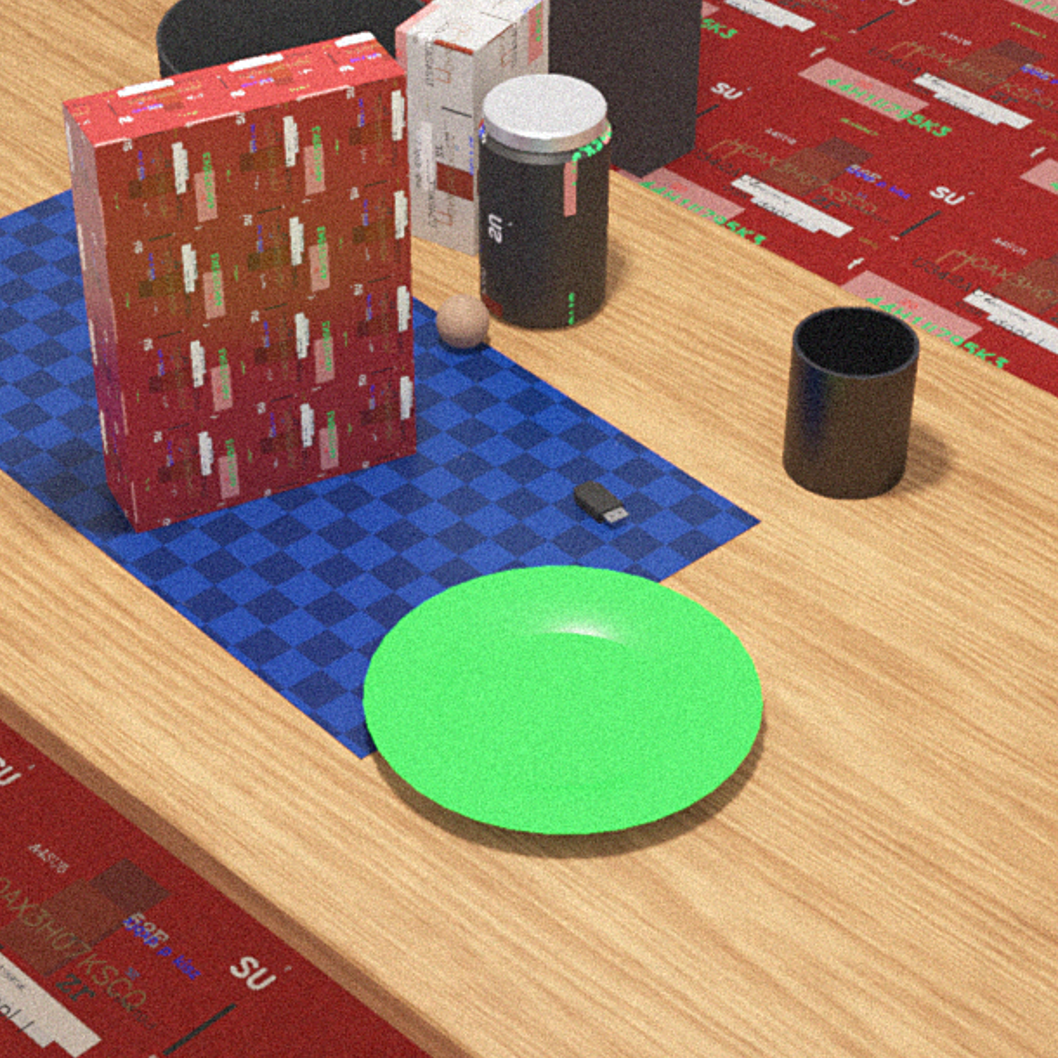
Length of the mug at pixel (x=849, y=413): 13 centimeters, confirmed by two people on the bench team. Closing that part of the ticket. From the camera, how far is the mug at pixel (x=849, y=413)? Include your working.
Real size = 13.0 cm (given)
Opposite edges: (837, 497), (860, 308)
Size in the image = √((860 − 837)² + (497 − 308)²) = 190 px
Focal length ≈ 2720 px
Distance from the camera = focal length × real size ÷ size in the image = 2720 × 13.0 ÷ 190 = 186.1 cm
